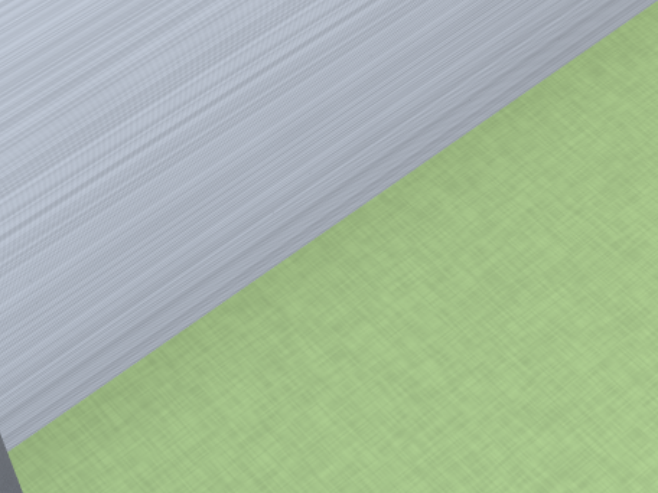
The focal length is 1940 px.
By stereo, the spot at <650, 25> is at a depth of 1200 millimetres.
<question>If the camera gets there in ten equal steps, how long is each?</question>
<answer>120 millimetres</answer>
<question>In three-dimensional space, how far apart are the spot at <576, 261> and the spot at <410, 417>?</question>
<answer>139 millimetres</answer>
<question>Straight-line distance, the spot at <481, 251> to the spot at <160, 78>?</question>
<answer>262 millimetres</answer>
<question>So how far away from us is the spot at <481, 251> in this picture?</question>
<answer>1102 millimetres</answer>
